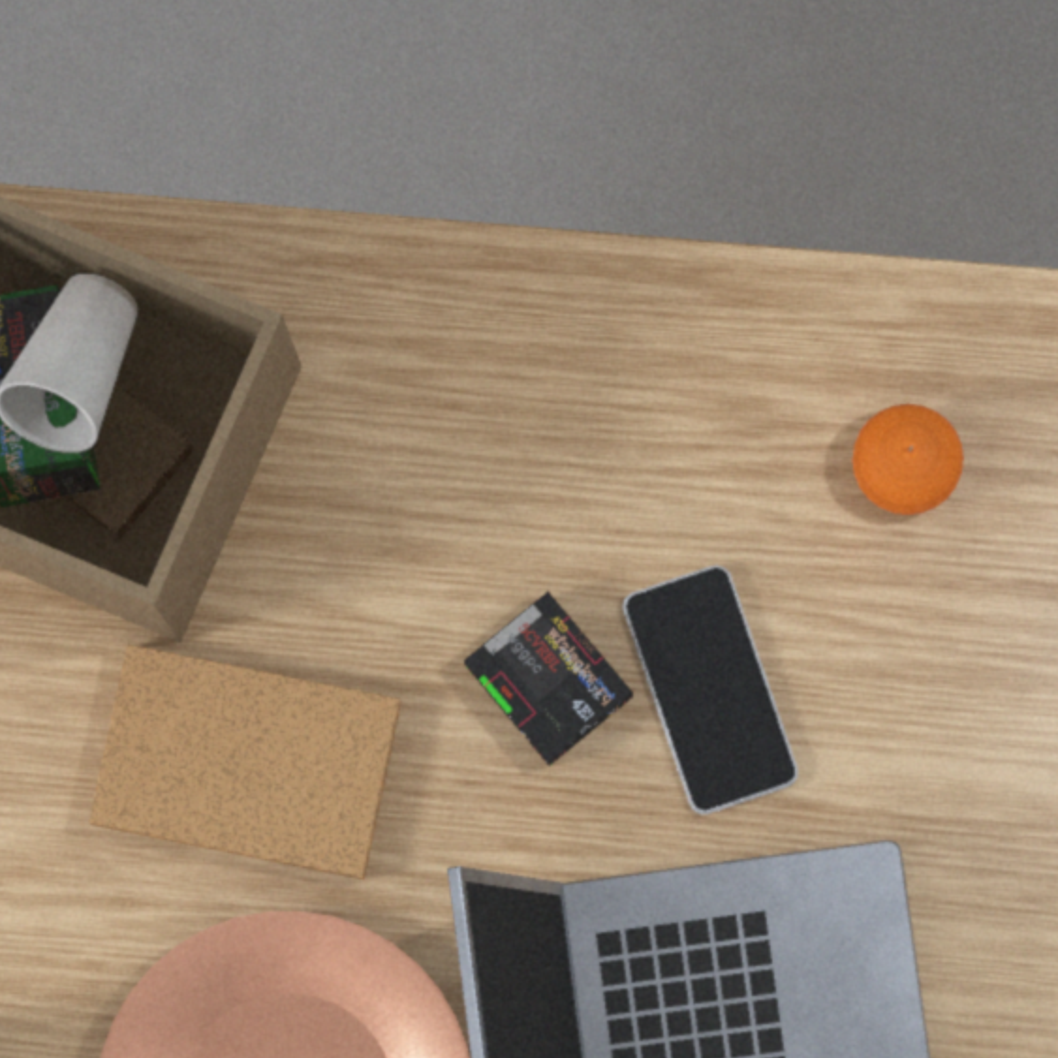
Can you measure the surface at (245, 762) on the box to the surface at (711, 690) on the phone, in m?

~0.31 metres

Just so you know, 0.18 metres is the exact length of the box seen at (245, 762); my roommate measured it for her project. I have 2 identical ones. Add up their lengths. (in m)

That comes to 0.36 metres.

